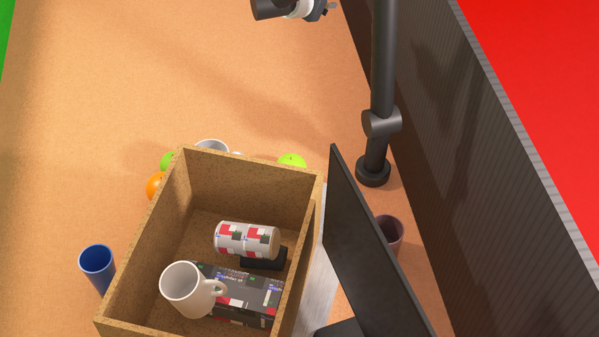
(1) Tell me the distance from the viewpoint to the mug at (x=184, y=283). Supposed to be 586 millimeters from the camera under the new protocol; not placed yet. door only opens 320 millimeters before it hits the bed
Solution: 1194 millimeters
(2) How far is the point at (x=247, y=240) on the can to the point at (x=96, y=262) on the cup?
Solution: 322 millimeters
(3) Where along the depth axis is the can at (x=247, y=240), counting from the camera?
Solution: 1210 millimeters
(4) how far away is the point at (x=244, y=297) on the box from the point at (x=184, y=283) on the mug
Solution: 118 millimeters
